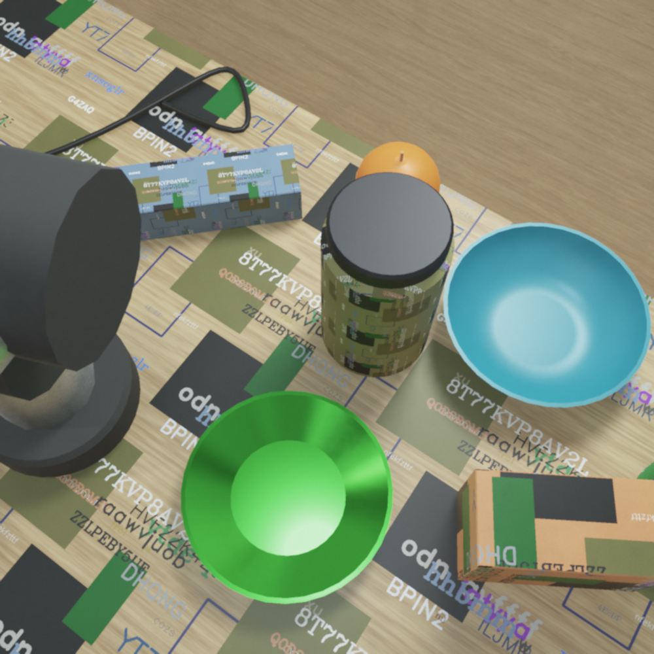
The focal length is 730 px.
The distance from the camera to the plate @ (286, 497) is 510 millimetres.
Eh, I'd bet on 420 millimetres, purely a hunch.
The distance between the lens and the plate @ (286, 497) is 510 millimetres.
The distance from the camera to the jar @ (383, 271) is 417 millimetres.
